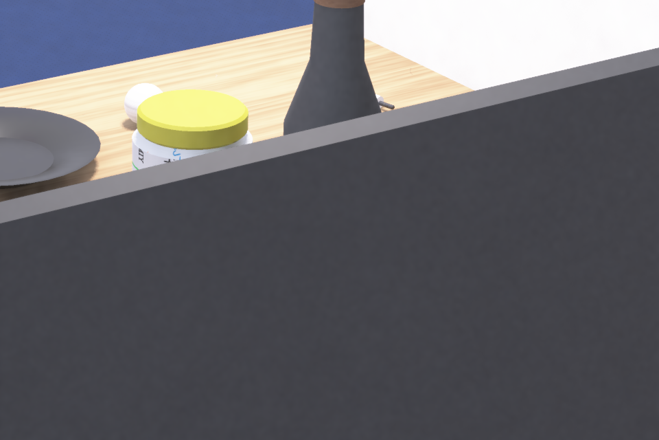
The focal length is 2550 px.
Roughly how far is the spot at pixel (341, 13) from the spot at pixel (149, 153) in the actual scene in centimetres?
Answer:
17.6 cm
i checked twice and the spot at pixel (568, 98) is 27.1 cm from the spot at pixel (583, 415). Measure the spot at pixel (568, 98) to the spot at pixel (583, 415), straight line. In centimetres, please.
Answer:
27.1 cm
